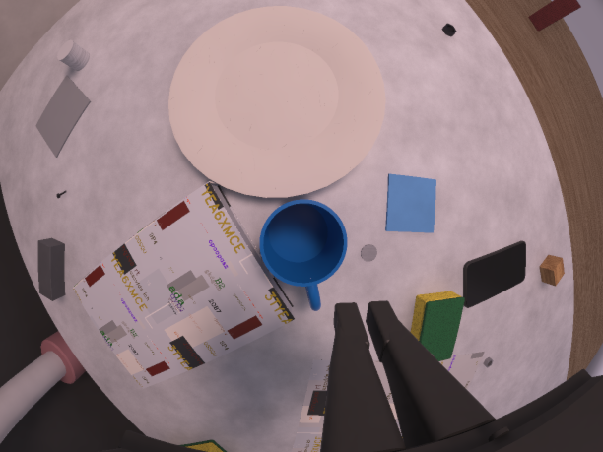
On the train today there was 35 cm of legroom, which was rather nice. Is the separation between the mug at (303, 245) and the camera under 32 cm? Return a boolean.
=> True
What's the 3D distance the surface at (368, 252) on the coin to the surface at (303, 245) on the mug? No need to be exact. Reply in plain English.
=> That's roughly 7 cm.
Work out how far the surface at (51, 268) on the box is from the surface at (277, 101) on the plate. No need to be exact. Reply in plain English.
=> Around 37 cm.
